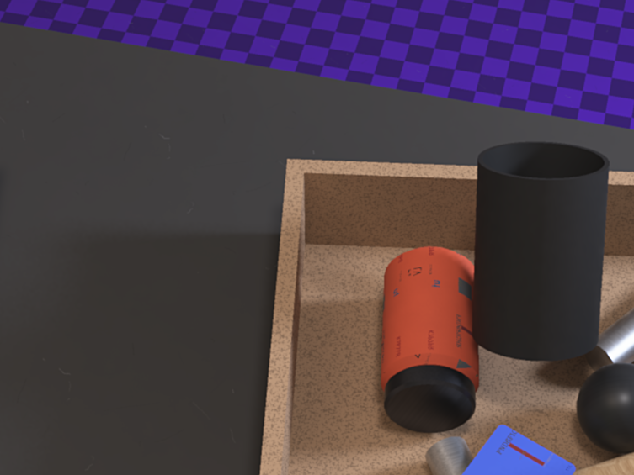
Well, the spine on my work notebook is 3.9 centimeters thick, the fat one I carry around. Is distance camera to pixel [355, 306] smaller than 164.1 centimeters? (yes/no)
yes
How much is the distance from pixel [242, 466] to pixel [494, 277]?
19.7 centimeters
